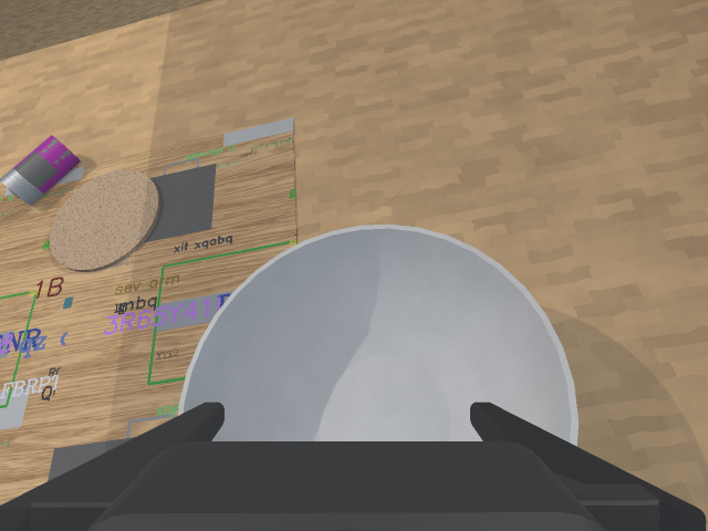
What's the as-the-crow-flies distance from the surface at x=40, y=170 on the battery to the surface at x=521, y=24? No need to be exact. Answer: approximately 0.45 m
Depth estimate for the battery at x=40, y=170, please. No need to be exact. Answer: approximately 0.44 m
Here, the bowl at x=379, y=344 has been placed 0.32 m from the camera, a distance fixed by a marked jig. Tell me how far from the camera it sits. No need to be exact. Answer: 0.32 m
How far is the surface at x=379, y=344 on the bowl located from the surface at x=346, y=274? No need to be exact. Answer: approximately 0.05 m
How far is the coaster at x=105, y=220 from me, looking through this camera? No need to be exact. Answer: approximately 0.43 m
